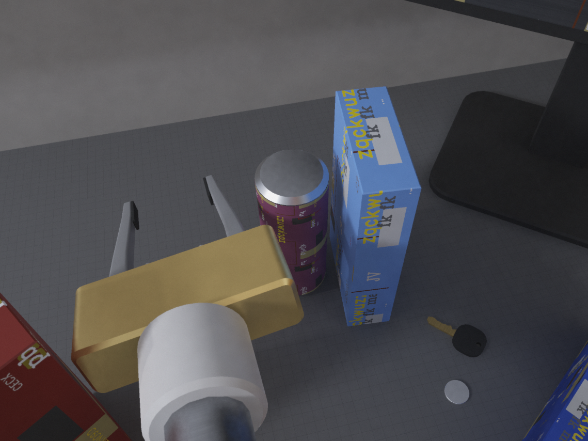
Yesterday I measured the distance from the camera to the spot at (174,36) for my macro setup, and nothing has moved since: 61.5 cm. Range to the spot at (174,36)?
61.5 cm
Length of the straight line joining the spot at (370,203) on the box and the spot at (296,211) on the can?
Approx. 6.7 cm
